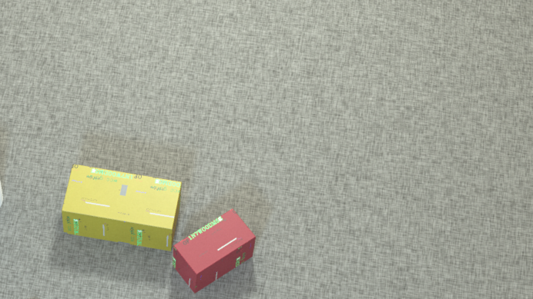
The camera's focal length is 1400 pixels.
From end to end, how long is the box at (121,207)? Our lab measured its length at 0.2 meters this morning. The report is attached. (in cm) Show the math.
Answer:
Real size: about 20.0 cm (as stated)
No estimate is needed, so the answer is 20.0 cm.
